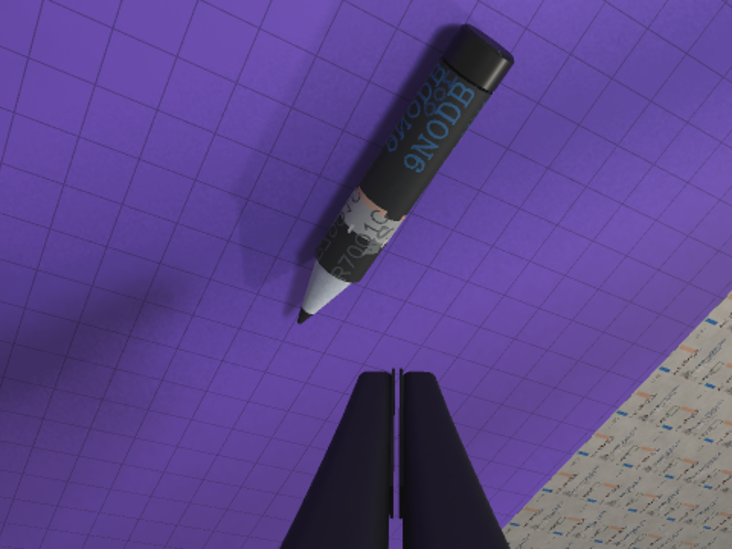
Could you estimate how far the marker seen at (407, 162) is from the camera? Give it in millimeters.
204
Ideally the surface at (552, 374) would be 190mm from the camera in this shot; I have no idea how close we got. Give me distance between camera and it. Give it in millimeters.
295
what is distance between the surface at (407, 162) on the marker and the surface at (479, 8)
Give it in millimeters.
50
